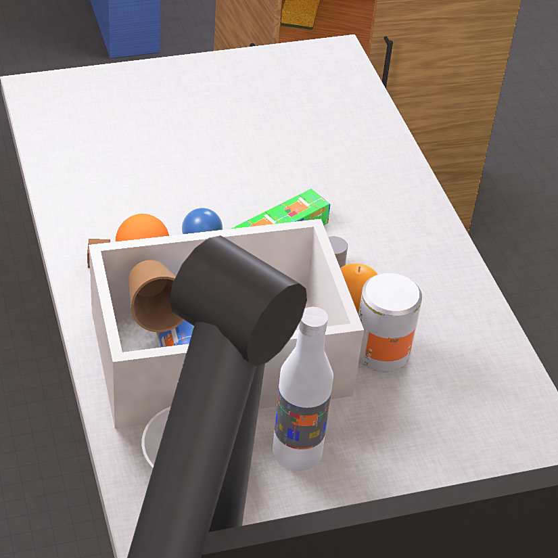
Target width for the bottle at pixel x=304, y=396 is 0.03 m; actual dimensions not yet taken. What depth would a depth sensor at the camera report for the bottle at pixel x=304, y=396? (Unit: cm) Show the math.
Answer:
Real size: about 5.9 cm
Edge pixels: (278, 385), (330, 392)
Size in the image = sqrt((330 - 278)^2 + (392 - 385)^2) = 52 px
Focal length: about 1360 px
Depth = focal length * real size / size in the image = 1360 * 5.9 / 52 = 154.3 cm
